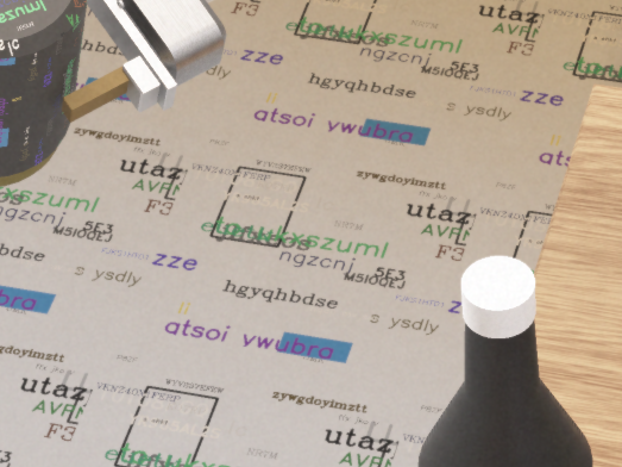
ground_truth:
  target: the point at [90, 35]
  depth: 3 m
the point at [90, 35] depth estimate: 3 m
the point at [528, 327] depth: 1.23 m
